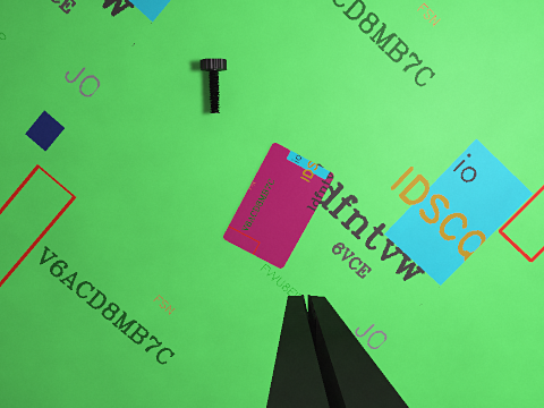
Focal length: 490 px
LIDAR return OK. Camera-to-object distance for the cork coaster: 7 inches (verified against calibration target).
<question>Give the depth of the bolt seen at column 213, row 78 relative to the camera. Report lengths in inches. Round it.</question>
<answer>14 inches</answer>
